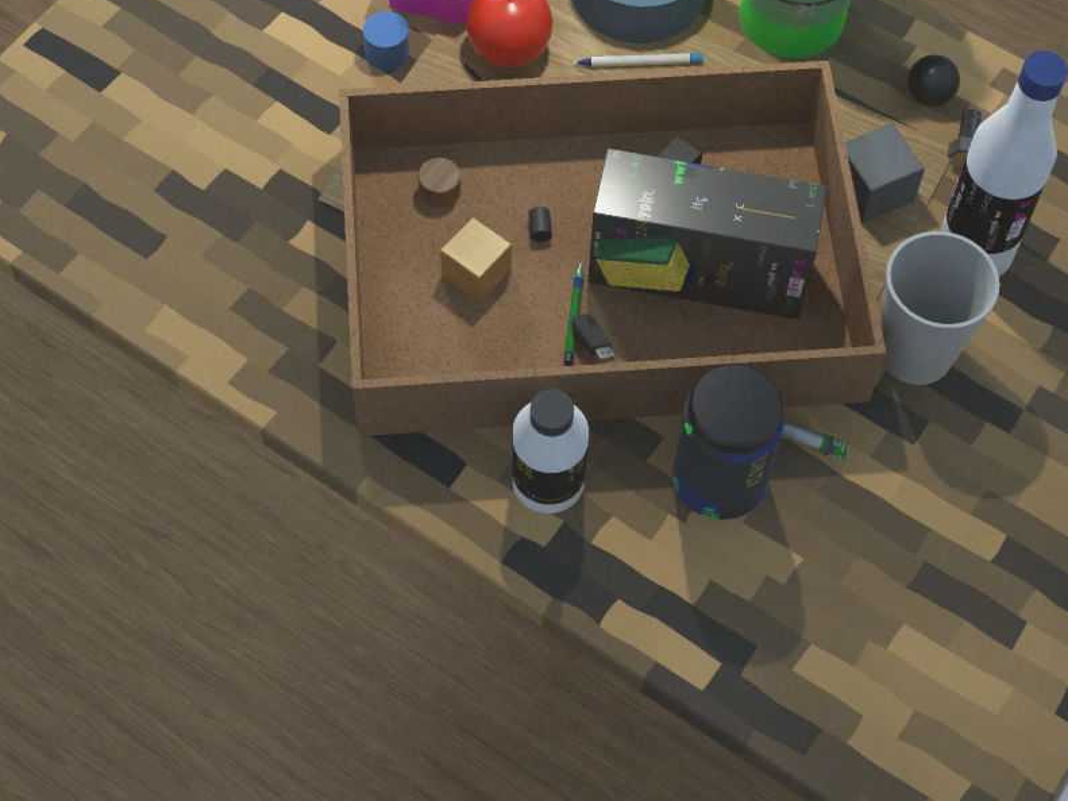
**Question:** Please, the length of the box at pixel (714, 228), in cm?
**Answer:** 16 cm

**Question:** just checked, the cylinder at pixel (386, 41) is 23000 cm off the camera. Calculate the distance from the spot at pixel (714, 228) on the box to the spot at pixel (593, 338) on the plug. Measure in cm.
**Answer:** 12 cm

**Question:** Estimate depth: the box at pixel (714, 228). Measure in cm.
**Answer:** 144 cm

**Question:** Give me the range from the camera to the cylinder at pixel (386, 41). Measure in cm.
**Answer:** That 23000 cm doesn't fit this picture. I'd estimate 161 cm.

